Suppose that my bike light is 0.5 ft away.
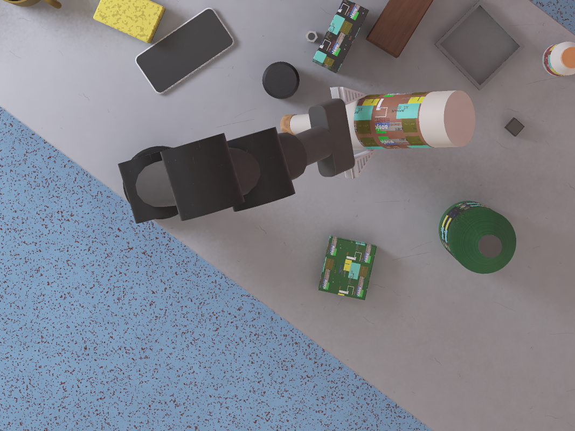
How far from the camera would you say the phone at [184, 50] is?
Approximately 8.5 ft.
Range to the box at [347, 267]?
8.5 ft, roughly.
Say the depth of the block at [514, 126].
The camera is 8.4 ft from the block at [514, 126].
